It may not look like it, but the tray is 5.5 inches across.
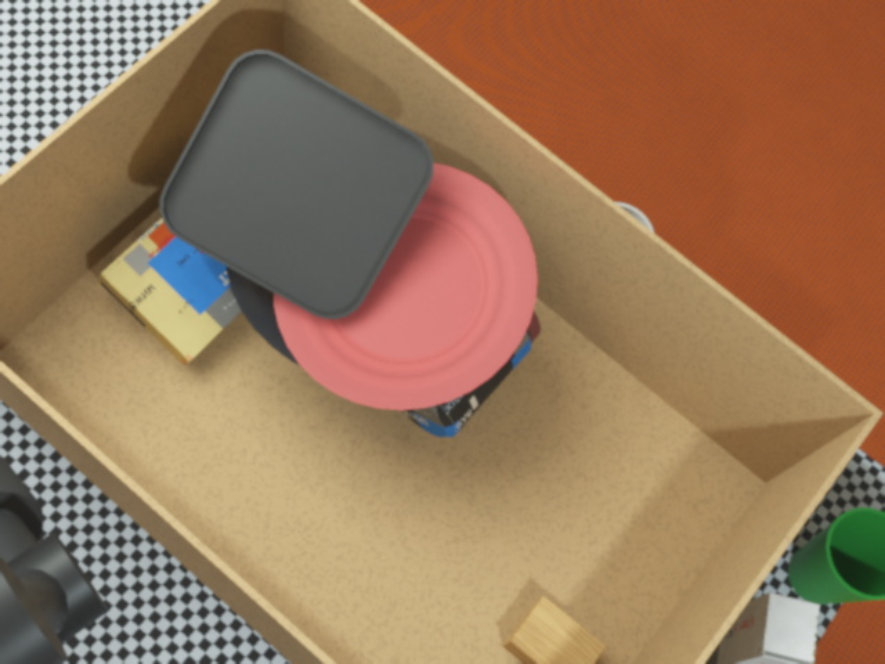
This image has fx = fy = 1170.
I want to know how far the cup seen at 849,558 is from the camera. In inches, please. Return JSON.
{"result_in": 31.8}

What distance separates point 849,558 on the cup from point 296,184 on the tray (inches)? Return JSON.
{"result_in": 17.8}

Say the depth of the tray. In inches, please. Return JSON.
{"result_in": 28.5}

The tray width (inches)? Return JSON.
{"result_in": 5.5}

